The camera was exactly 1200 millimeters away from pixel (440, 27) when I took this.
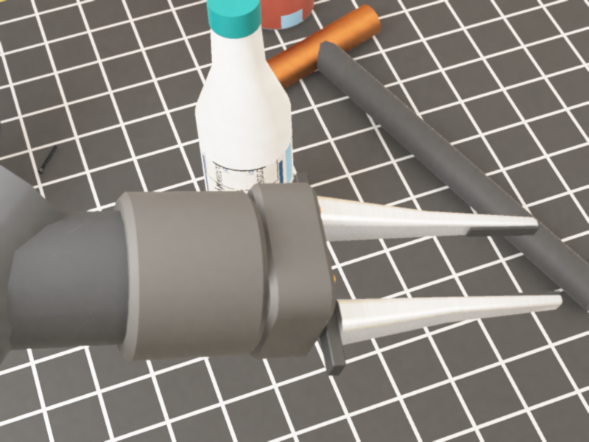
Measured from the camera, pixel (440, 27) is 1200 millimeters away.
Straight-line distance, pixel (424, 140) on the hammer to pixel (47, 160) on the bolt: 377 millimeters.
